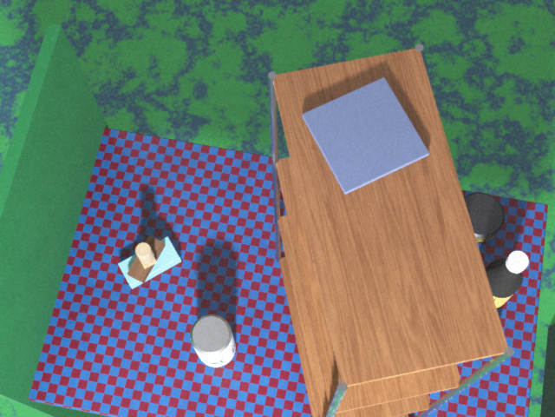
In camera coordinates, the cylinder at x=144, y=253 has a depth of 1.44m.
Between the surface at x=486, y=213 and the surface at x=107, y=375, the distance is 0.72m.
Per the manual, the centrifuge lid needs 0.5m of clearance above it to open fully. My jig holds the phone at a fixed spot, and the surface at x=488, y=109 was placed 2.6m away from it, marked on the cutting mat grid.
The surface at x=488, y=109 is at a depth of 2.6m.
